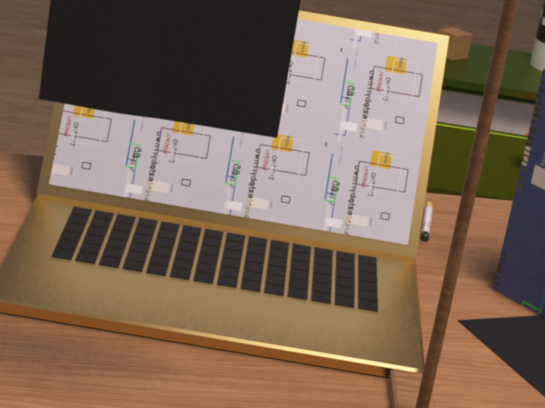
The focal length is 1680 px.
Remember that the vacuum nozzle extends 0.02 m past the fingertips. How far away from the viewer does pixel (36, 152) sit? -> 3.29 m
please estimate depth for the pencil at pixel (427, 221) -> 1.56 m
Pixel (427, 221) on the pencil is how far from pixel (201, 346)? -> 0.37 m
